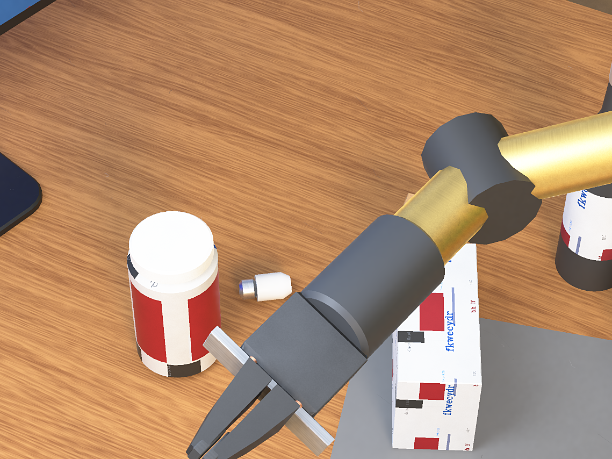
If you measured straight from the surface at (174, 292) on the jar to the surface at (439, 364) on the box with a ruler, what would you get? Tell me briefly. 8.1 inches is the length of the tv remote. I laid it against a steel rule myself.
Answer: Roughly 8 inches in a straight line.
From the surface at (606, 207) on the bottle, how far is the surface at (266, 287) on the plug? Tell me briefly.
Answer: roughly 11.1 inches
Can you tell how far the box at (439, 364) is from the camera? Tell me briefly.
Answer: It's 49.2 inches away.
